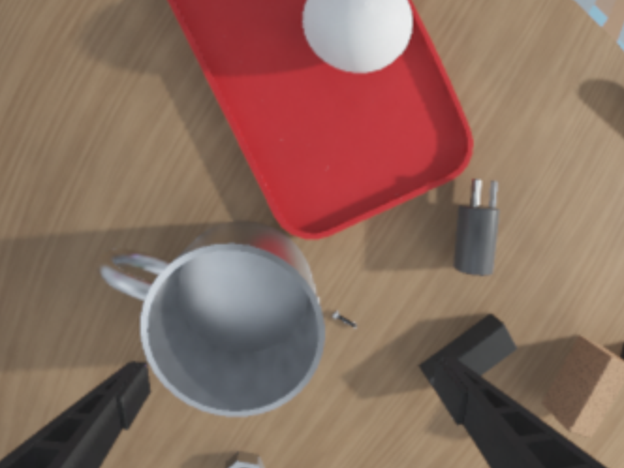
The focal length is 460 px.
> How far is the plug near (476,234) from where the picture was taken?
25.8 centimeters
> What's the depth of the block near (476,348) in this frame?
27.4 centimeters
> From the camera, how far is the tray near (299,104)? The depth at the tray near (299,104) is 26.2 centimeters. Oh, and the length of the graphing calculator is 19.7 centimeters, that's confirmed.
26.2 centimeters
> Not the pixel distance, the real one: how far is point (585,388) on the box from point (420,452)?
13 centimeters
